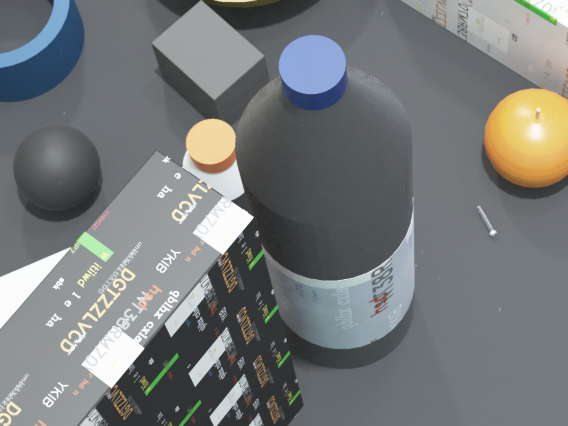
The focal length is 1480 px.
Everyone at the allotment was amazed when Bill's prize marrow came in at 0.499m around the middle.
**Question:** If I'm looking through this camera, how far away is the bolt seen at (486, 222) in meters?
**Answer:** The bolt seen at (486, 222) sits about 0.957m away.

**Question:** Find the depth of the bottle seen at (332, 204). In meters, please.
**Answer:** The depth is 0.709m.

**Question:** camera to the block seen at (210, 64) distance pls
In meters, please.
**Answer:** The camera is 0.97m from the block seen at (210, 64).

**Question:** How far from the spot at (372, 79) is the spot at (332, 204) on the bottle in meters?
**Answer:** Roughly 0.068m in a straight line.

